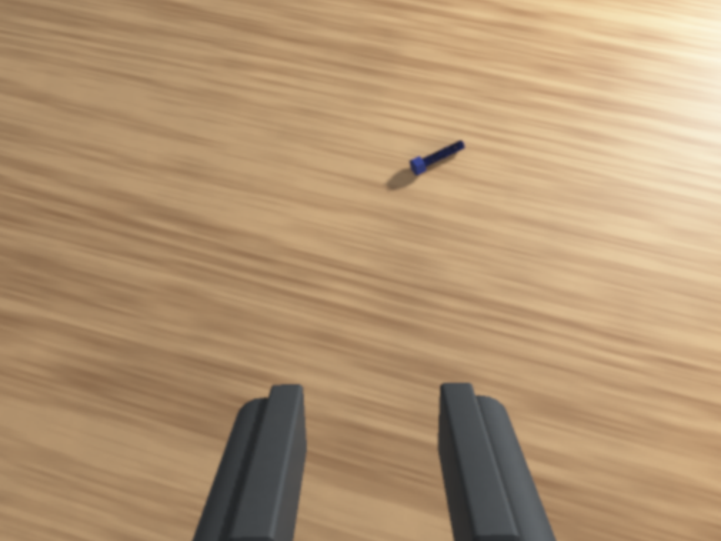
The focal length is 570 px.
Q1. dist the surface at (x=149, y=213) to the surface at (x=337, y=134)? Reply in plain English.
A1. About 116 mm, straight-line.

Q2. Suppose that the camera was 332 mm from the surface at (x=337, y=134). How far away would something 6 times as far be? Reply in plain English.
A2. That would be 1992 mm.

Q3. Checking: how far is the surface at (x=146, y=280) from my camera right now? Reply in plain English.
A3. It's 300 mm away.

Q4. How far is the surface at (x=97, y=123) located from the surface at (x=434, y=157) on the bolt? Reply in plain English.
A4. It comes to 202 mm.

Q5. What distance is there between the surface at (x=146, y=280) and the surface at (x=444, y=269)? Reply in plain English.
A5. I get 157 mm.

